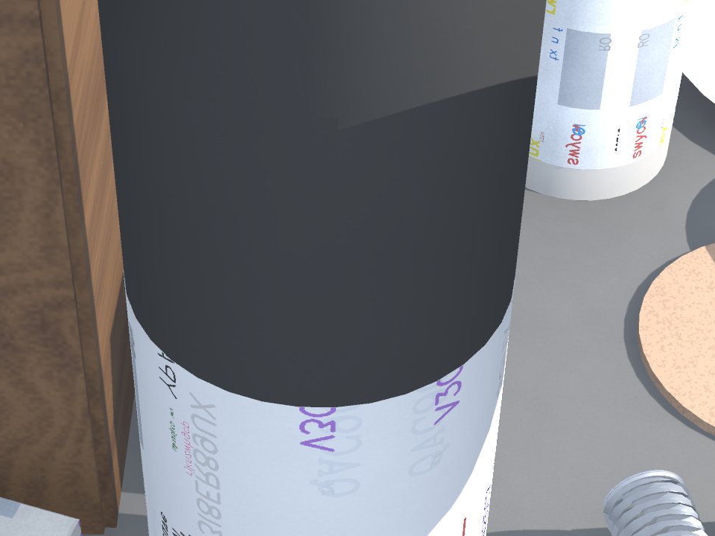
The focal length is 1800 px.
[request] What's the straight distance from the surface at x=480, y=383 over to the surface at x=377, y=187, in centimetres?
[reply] 7.8 cm.
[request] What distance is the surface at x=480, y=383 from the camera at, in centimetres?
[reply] 39.6 cm.
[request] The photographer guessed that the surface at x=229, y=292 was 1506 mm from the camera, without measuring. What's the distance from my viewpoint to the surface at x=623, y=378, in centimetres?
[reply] 59.3 cm.
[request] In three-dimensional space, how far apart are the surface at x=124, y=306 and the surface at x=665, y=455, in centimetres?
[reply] 17.6 cm.
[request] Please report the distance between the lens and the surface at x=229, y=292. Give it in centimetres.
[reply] 35.6 cm.
